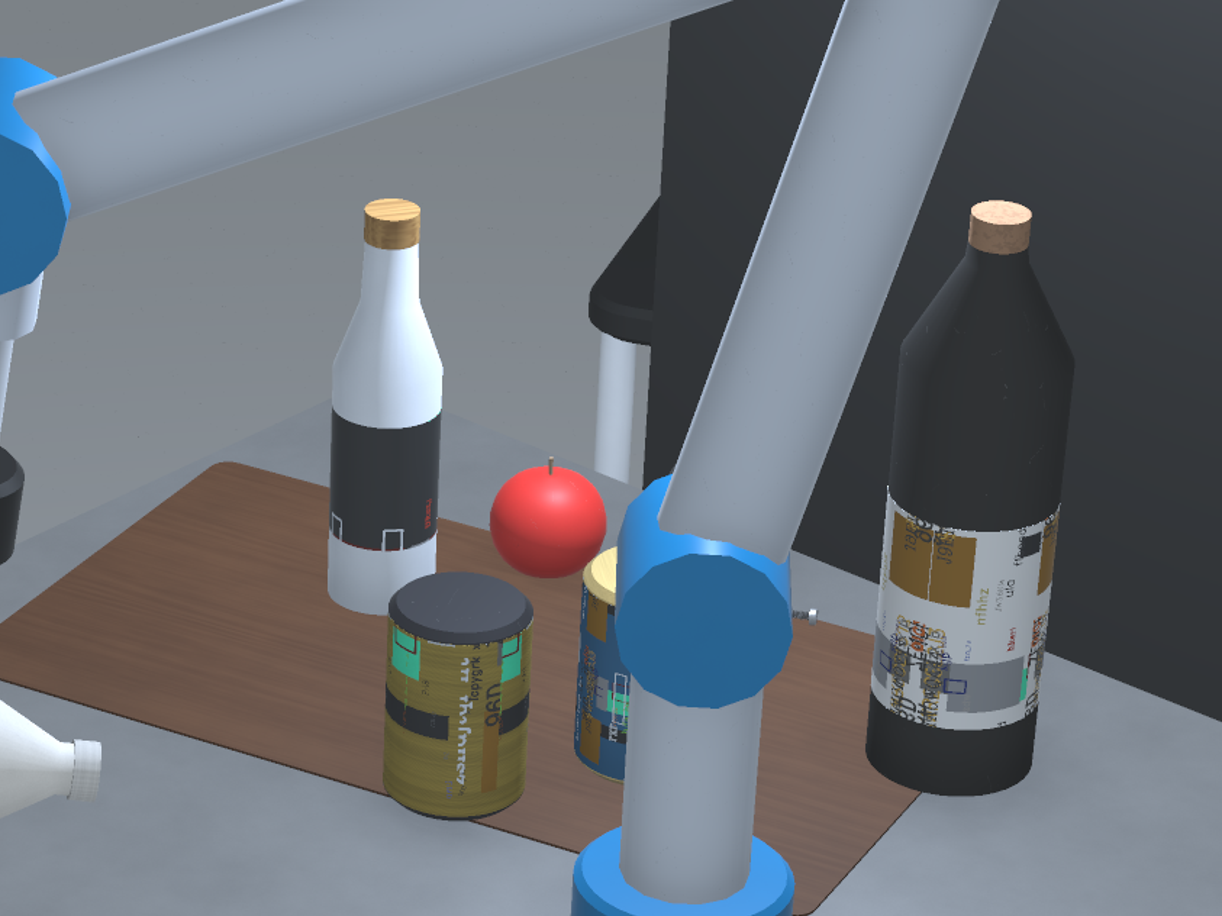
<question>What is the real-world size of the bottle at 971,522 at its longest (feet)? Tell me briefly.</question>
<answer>Around 1 foot, longest side.</answer>
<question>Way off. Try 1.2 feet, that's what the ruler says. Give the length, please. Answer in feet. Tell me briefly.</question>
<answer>1.2 feet end to end.</answer>
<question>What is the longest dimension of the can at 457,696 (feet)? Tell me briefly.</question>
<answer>0.5 feet.</answer>
